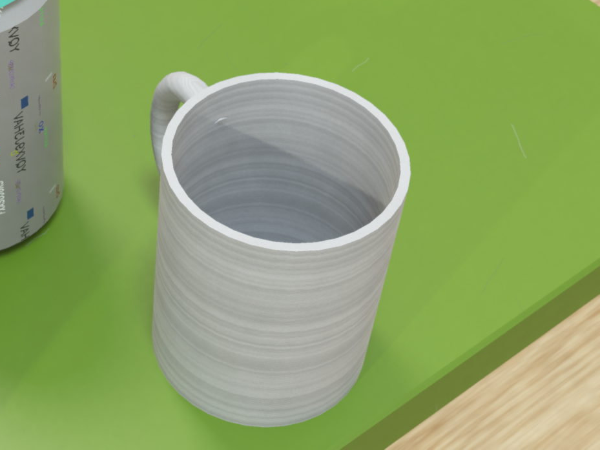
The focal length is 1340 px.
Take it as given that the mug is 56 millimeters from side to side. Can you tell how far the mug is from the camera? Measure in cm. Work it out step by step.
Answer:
Physical size = 5.6 cm (given)
Edges: (156, 248), (391, 251)
Size in pixels = sqrt((391 - 156)^2 + (251 - 248)^2) = 235 px
Distance from the camera = focal length * physical size / size in pixels = 1340 * 5.6 / 235 = 31.9 cm
